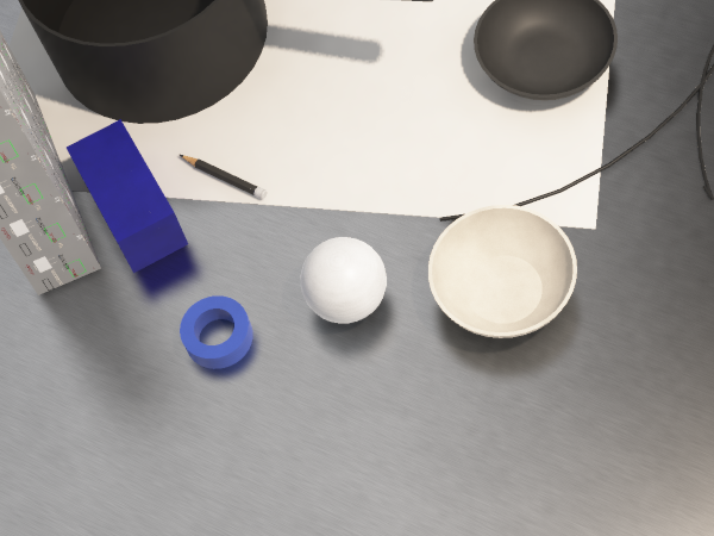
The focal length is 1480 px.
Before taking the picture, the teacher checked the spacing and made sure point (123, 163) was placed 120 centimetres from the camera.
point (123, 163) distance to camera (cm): 120
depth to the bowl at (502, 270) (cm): 116.6
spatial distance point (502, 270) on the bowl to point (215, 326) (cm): 23.1
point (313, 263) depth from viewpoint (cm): 112.5
